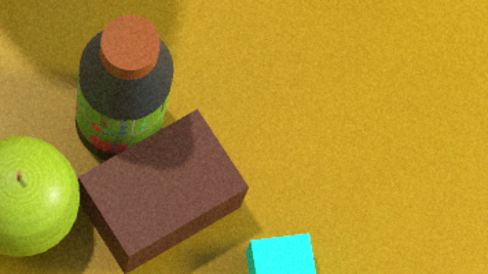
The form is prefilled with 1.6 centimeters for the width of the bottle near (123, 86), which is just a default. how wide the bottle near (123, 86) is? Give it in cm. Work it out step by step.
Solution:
Distance from the camera ≈ 84.1 cm
Edges: (79, 84), (168, 92)
Apparent span = √((168 − 79)² + (92 − 84)²) = 89 px
Focal length ≈ 1610 px
Real span = distance from the camera × apparent span ÷ focal length = 84.1 × 89 ÷ 1610 = 4.6 cm
